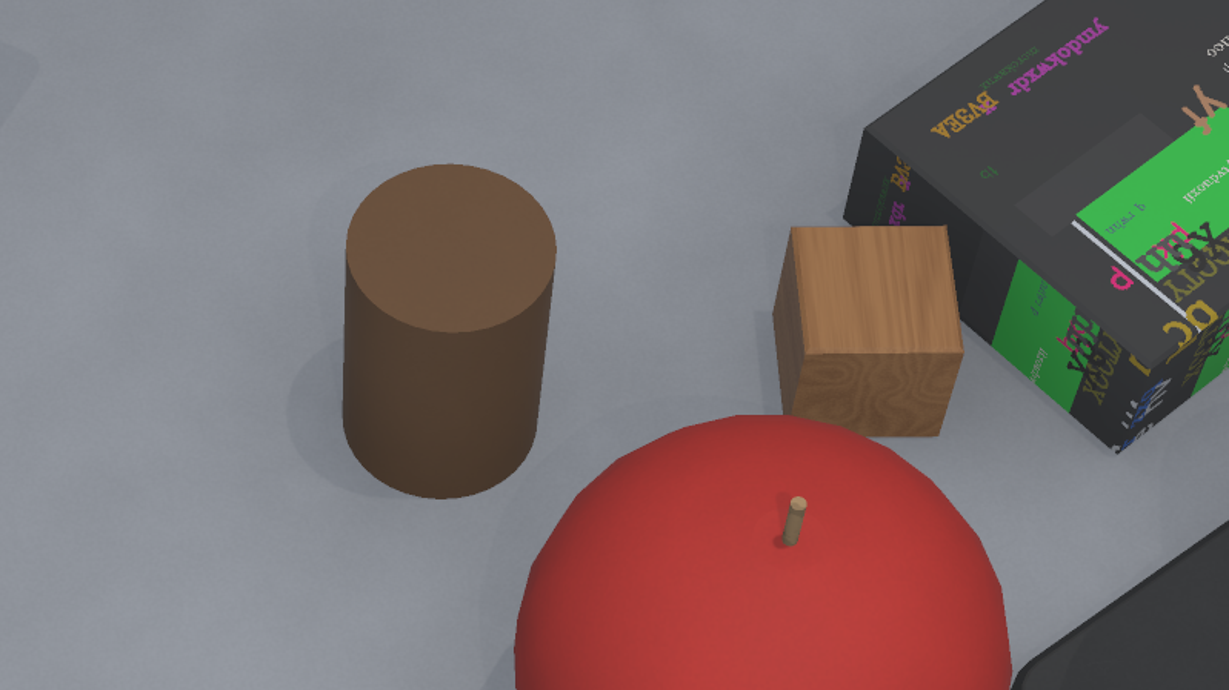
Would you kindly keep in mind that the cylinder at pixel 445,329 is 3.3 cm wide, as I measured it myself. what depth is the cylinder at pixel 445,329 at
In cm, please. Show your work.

Physical span ≈ 3.3 cm (given)
Endpoints: (345, 326), (546, 336)
Span in pixels = √((546 − 345)² + (336 − 326)²) = 201 px
Focal length ≈ 3210 px
Depth = focal length × physical span / span in pixels = 3210 × 3.3 / 201 = 52.7 cm
